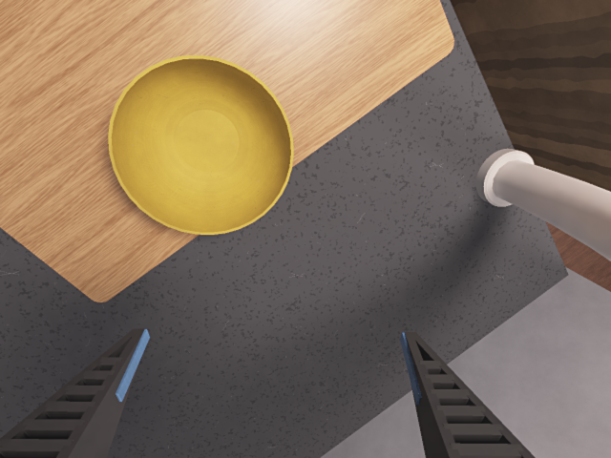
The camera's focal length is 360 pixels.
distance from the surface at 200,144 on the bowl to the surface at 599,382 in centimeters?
68.7 centimeters
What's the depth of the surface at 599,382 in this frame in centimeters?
56 centimeters
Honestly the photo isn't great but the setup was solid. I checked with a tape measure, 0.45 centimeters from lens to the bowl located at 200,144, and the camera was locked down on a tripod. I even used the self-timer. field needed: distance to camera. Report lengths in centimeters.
I think there's been a mix-up: it looks like 45.7 centimeters, not 0.45 centimeters.
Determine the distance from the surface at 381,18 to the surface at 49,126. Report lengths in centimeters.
41.7 centimeters
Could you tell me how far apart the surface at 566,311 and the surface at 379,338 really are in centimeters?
34.6 centimeters
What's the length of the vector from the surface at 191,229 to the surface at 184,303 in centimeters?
17.2 centimeters
